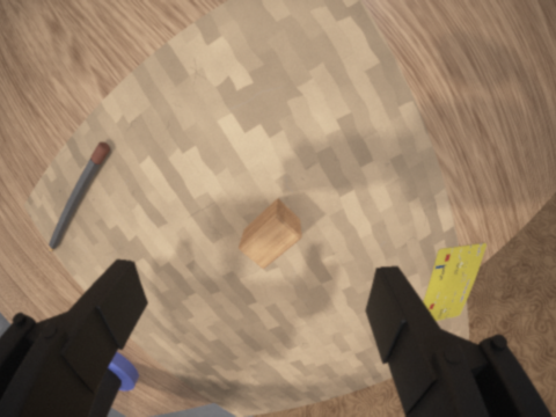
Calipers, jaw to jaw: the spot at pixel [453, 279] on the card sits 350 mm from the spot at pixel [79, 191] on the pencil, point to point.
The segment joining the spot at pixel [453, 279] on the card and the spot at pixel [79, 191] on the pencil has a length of 350 mm.
